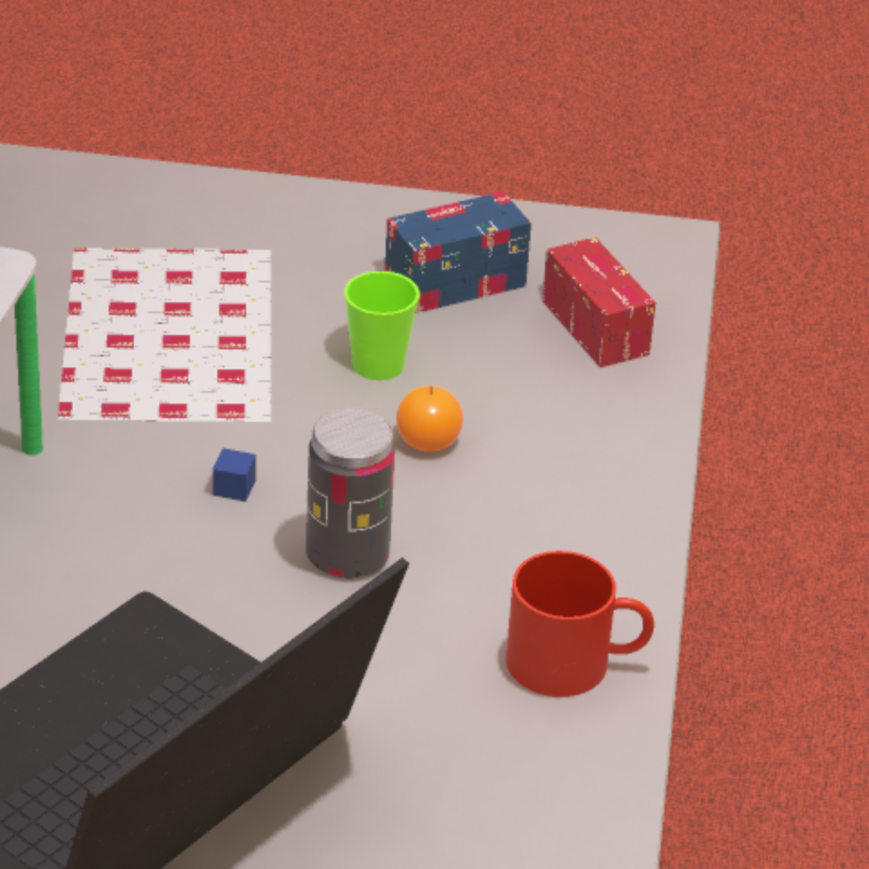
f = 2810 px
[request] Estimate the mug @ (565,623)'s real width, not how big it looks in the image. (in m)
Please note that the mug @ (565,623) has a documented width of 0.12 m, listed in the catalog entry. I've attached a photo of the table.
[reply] 0.12 m
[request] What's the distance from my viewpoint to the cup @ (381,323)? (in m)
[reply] 2.68 m
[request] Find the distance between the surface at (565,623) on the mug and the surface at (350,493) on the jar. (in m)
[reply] 0.23 m
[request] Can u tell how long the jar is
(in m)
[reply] 0.15 m
